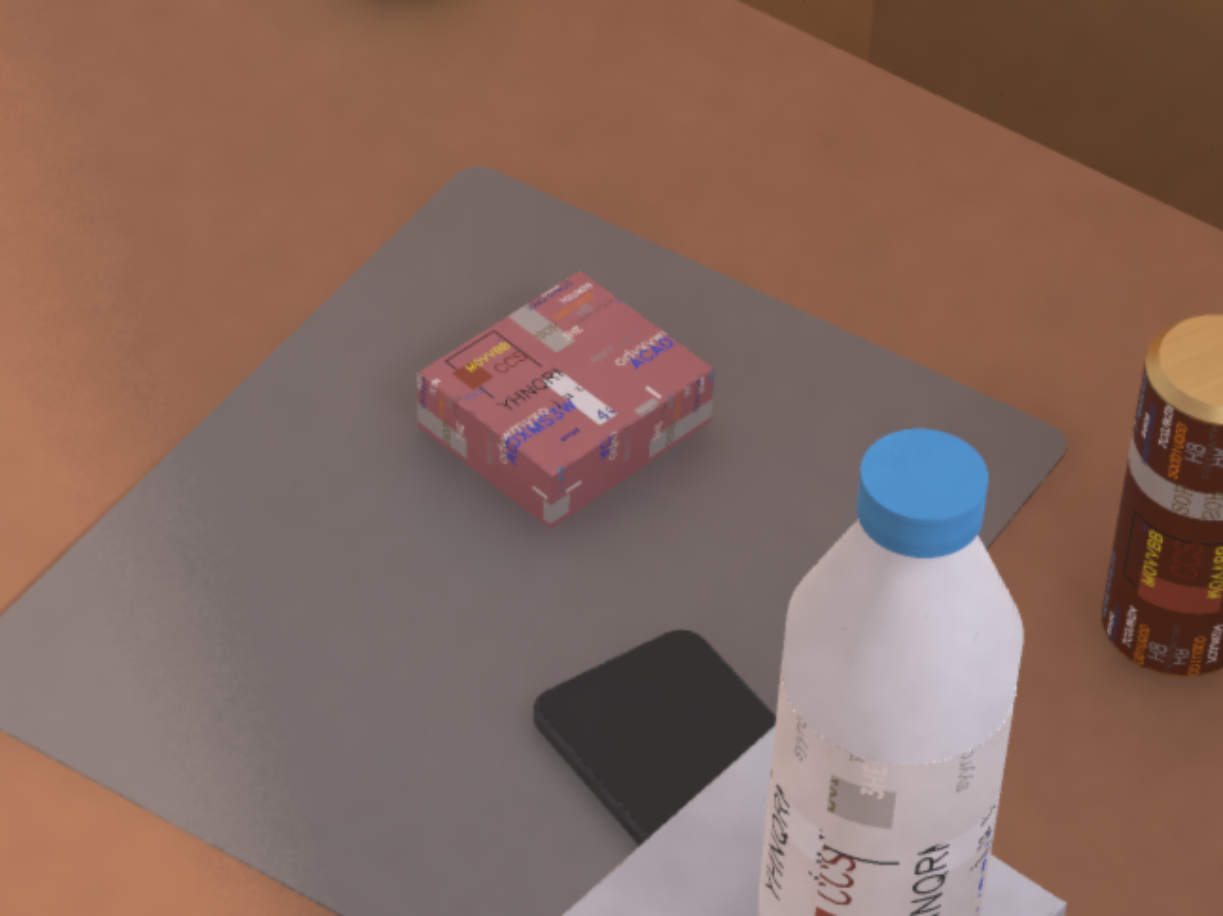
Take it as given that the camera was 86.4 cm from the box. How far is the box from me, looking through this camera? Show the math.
Distance from the camera = 86.4 cm (your figure)
There's nothing to calculate: the depth is 86.4 cm.
